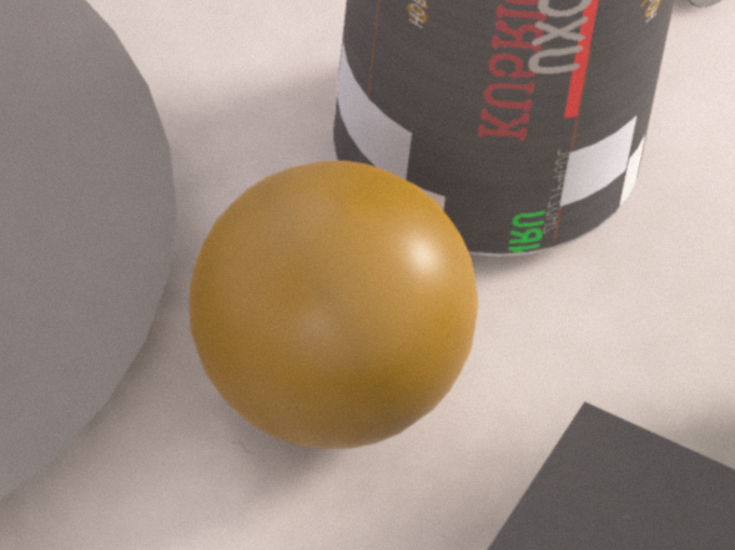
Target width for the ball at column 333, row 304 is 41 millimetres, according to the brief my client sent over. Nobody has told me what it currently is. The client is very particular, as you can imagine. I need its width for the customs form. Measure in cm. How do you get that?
Distance ≈ 66.6 cm
Edge pixels: (204, 241), (461, 369)
Span in the image = √((461 − 204)² + (369 − 241)²) = 287 px
Focal length ≈ 3440 px
Real span = distance × span in the image / focal length = 66.6 × 287 / 3440 = 5.6 cm
